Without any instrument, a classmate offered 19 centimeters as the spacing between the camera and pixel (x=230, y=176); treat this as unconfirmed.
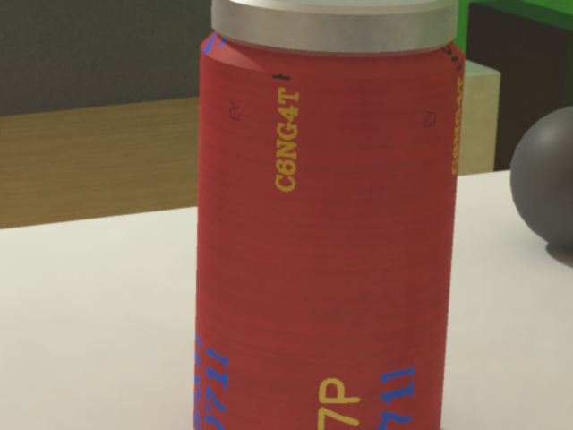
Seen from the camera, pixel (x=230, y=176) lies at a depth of 49 centimeters.
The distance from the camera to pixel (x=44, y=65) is 418 centimeters.
